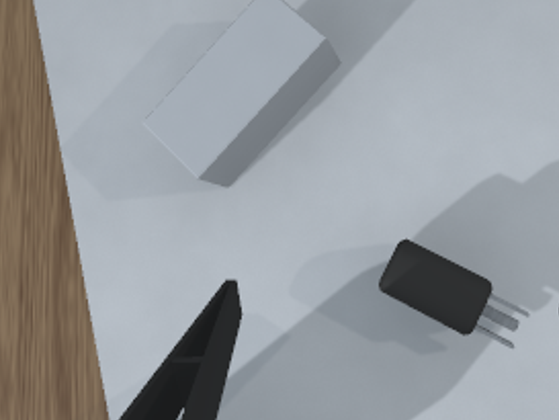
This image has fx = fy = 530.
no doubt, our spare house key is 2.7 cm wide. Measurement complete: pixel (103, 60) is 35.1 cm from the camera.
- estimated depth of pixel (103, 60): 35.1 cm
